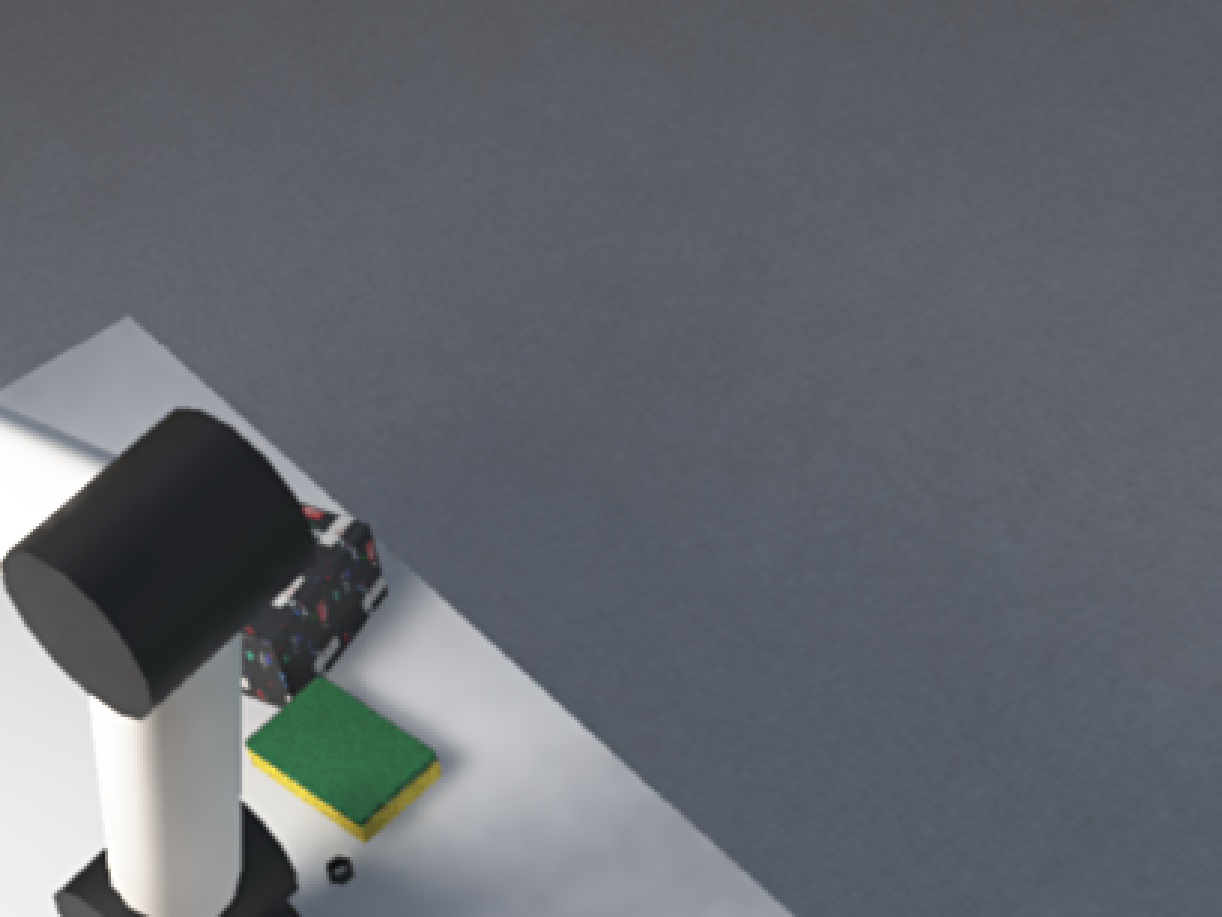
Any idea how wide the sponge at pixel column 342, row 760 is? Somewhere near 0.08 meters.
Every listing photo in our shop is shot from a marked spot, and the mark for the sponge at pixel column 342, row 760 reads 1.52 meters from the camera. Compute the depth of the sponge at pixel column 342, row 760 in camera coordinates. It's 1.52 meters away.
